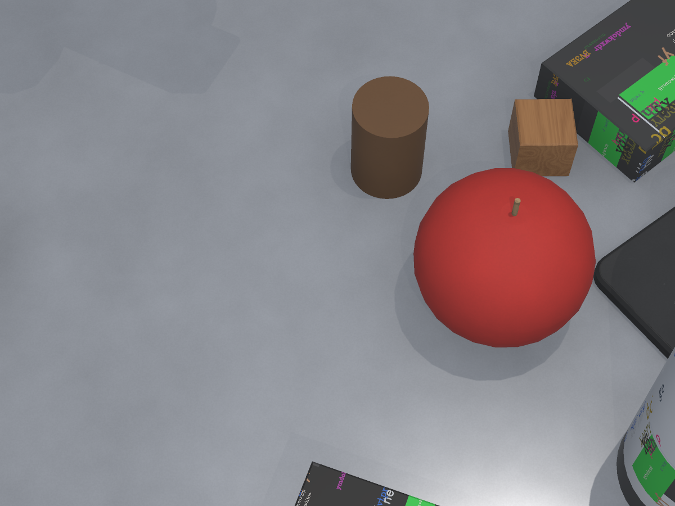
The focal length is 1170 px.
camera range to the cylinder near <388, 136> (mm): 543
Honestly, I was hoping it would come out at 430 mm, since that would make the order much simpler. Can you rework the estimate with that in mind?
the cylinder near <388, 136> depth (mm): 543
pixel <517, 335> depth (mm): 506
